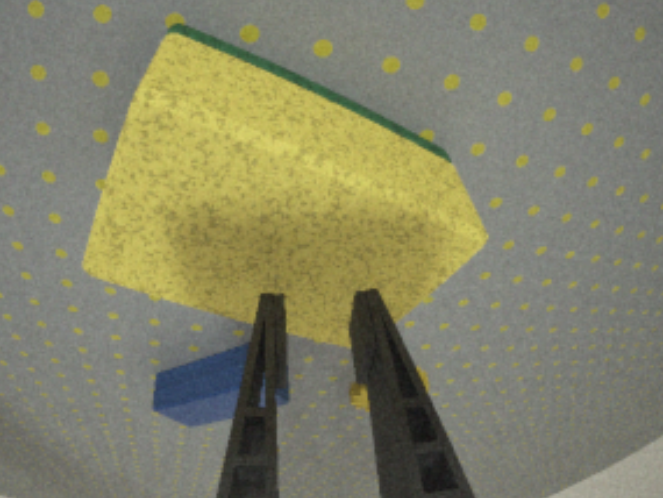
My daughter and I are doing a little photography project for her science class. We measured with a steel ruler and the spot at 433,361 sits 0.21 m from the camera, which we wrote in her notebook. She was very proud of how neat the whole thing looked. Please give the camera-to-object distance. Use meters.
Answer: 0.21 m
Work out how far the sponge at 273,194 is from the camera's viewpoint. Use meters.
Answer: 0.079 m
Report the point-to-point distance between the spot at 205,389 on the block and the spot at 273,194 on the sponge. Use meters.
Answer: 0.122 m
